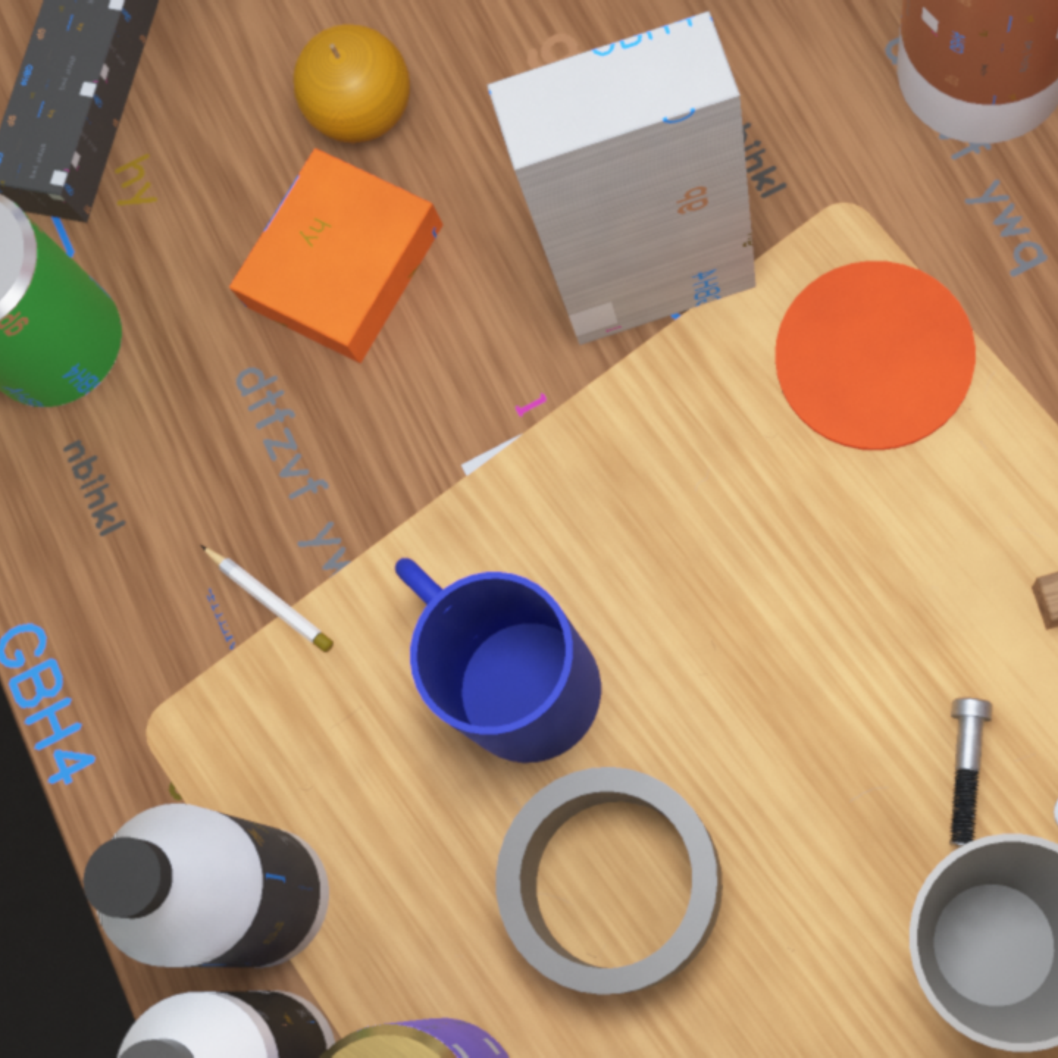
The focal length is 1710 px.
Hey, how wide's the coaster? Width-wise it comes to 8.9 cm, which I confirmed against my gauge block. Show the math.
Real size ≈ 8.9 cm (as stated)
There's nothing to calculate: the width is 8.9 cm.
